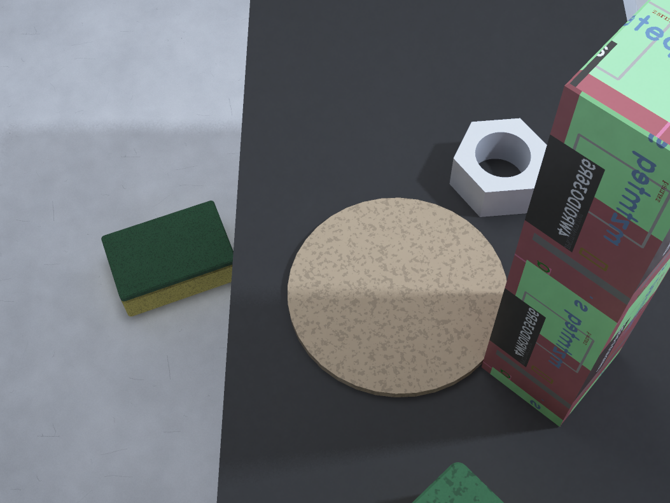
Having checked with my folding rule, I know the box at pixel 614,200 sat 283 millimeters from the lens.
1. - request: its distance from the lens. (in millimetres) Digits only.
283
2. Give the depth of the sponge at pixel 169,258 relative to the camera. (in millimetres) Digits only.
783
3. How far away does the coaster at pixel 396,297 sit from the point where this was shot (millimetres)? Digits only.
451
